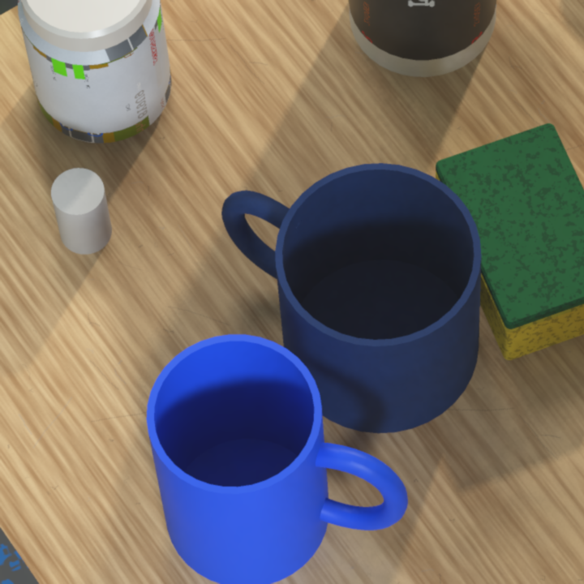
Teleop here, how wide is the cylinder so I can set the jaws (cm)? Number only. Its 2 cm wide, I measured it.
2

